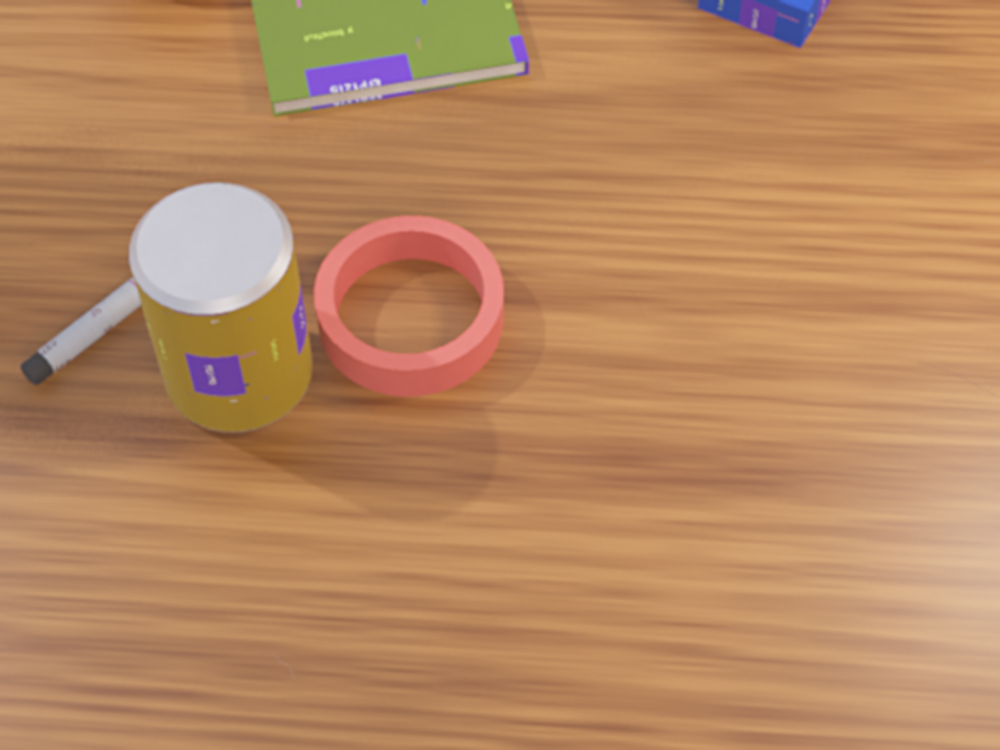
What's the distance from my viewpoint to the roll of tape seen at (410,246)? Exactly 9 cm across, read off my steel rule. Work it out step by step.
True size ~ 9.0 cm, as given
Edges: (316, 306), (502, 306)
Apparent size = 502 - 316 = 186 px
Focal length ~ 1850 px
Depth = focal length * true size / apparent size = 1850 * 9.0 / 186 = 89.5 cm
